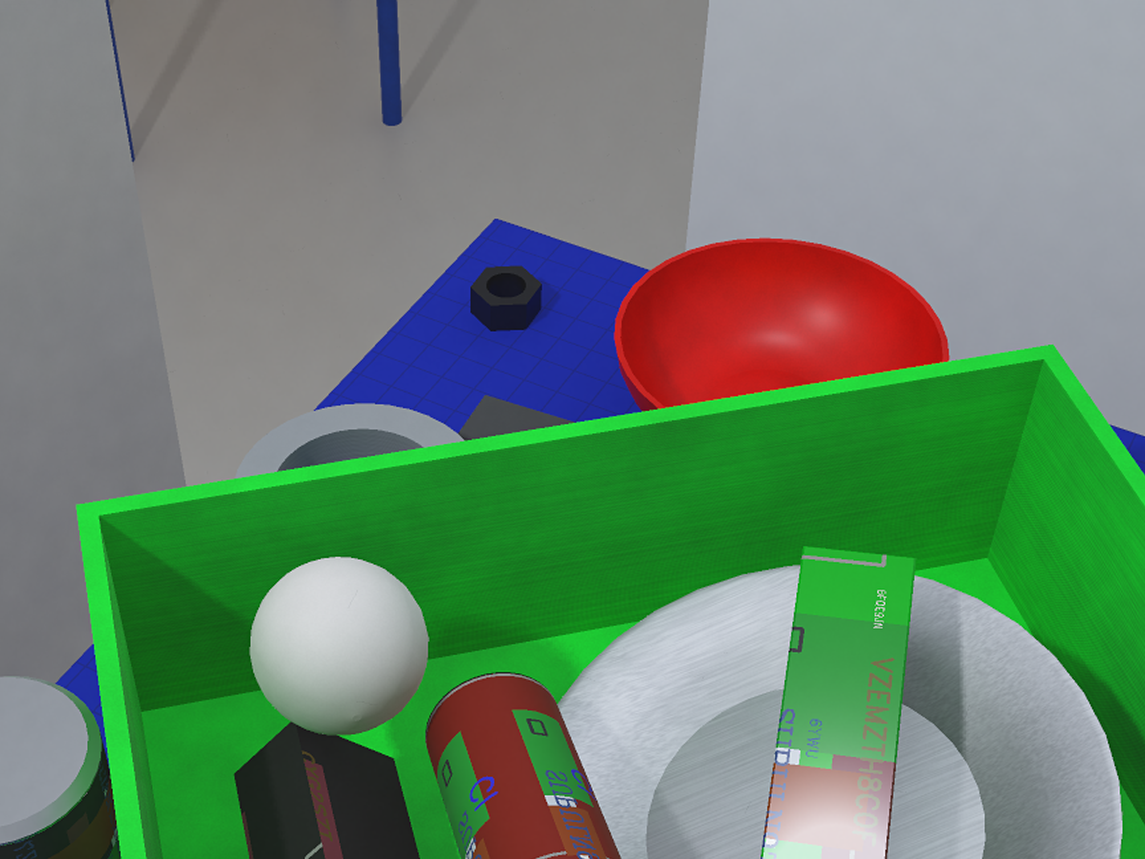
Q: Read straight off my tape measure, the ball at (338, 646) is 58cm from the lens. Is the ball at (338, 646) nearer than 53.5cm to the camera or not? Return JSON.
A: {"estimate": false}
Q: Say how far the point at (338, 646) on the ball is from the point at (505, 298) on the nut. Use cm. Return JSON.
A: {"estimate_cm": 30}
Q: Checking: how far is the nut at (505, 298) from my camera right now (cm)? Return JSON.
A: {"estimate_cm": 83.3}
